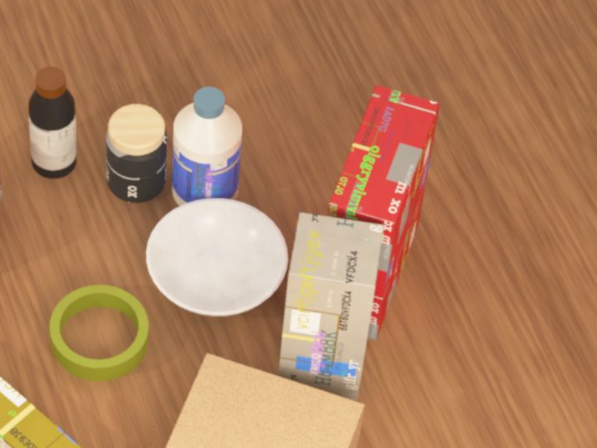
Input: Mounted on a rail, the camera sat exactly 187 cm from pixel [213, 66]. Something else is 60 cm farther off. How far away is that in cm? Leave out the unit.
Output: 247
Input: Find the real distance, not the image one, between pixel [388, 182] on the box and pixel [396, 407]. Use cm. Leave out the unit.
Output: 18
